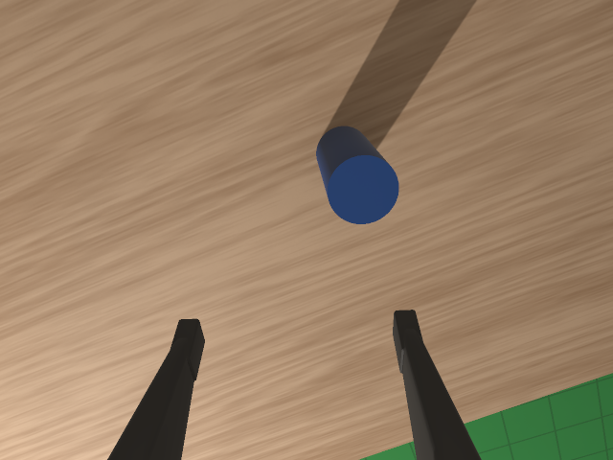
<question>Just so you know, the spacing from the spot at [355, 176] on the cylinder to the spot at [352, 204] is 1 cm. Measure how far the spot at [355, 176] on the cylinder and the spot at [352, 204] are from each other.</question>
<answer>That's given as 1 cm.</answer>
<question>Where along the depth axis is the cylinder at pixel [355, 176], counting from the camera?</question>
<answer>16 cm from the camera.</answer>
